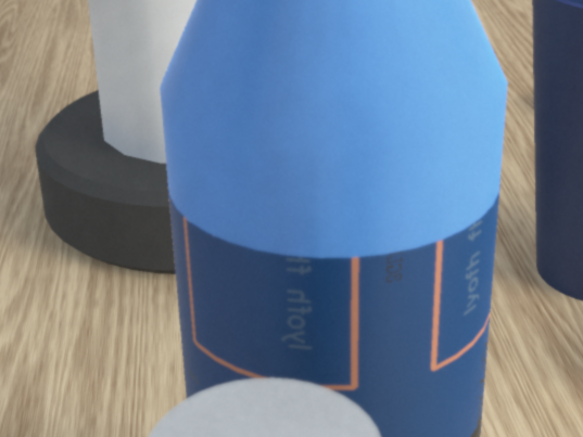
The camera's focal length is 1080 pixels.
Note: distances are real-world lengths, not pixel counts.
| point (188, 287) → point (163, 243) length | 19.4 centimeters |
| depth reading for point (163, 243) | 39.8 centimeters |
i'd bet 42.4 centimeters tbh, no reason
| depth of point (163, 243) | 39.8 centimeters |
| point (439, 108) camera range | 17.9 centimeters |
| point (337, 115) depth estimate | 17.5 centimeters |
